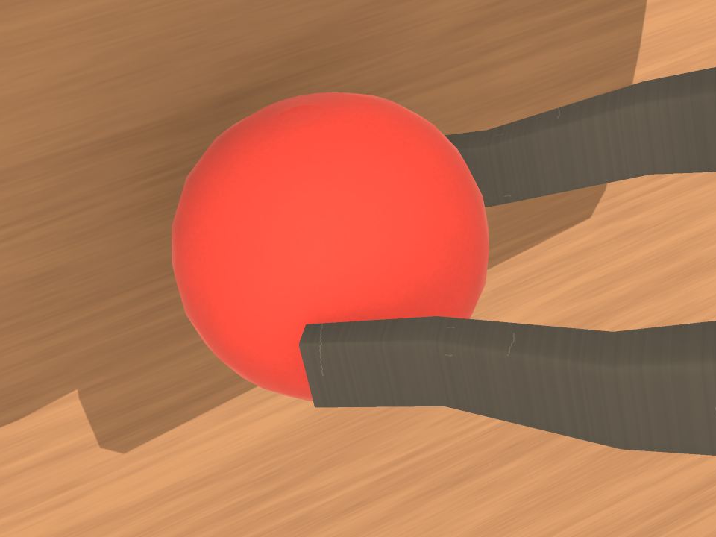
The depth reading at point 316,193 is 342mm.
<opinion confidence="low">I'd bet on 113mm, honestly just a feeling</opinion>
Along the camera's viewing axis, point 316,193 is 342mm out.
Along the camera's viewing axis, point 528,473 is 528mm out.
